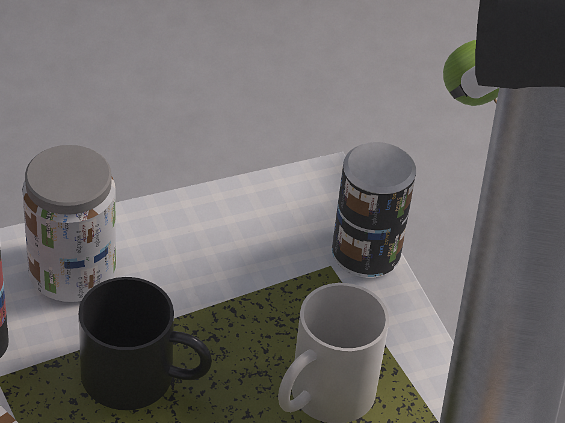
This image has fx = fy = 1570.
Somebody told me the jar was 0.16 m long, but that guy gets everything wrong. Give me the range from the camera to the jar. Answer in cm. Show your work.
Physical size ≈ 14.7 cm
Edge pixels: (68, 145), (70, 301)
Size in the image = sqrt((70 - 68)^2 + (301 - 145)^2) = 156 px
Distance = focal length * physical size / size in the image = 1570 * 14.7 / 156 = 147.9 cm
